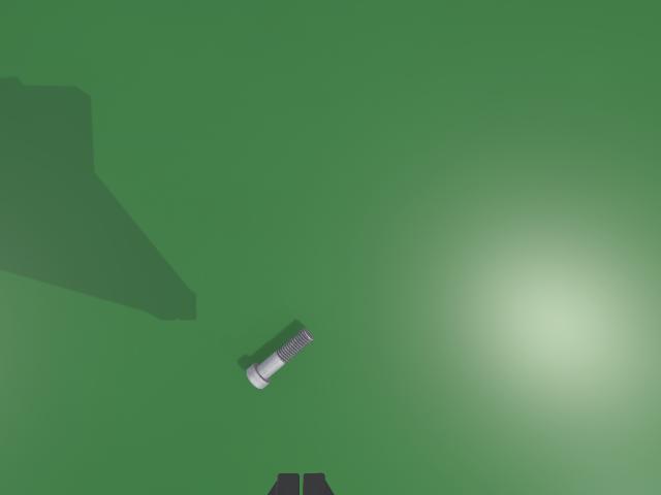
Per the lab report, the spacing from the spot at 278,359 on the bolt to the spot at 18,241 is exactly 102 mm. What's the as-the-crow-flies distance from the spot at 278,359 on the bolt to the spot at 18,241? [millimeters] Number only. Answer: 102
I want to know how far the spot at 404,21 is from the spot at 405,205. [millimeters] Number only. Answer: 63
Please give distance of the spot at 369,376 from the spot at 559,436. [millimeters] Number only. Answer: 81
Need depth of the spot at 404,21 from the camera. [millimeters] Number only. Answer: 191
